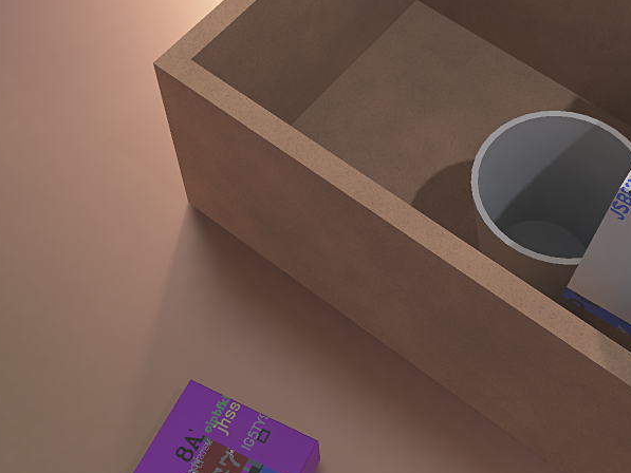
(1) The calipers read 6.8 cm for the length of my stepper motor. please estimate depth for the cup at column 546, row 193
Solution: around 57.2 cm
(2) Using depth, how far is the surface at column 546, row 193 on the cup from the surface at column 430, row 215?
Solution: around 6.3 cm
